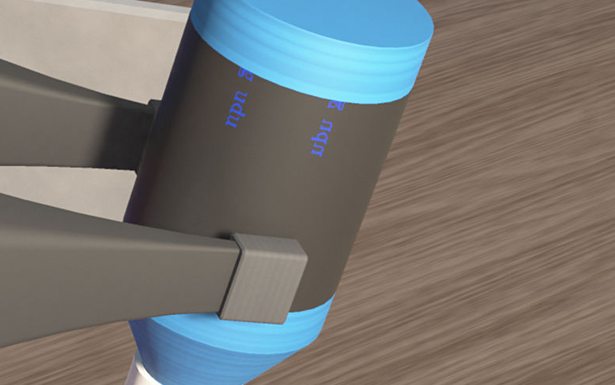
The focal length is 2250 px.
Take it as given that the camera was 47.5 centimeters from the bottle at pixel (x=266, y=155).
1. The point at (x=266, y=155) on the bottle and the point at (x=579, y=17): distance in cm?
309.8 centimeters
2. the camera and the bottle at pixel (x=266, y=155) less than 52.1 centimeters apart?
yes
